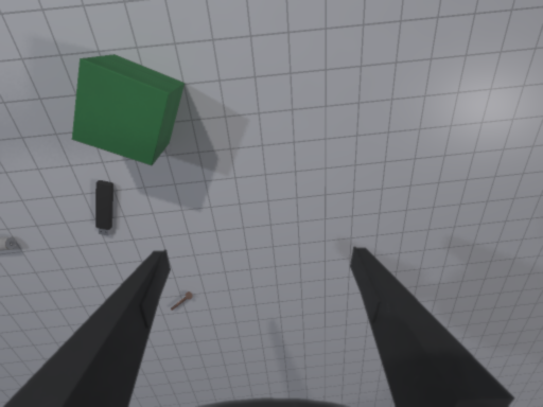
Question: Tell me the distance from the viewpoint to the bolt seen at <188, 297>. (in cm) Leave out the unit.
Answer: 27.1

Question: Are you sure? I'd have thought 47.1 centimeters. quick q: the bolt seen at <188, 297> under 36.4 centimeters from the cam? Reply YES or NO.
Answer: YES.

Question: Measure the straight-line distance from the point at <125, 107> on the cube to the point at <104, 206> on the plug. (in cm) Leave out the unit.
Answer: 9.9

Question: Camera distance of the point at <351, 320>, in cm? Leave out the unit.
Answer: 31.2

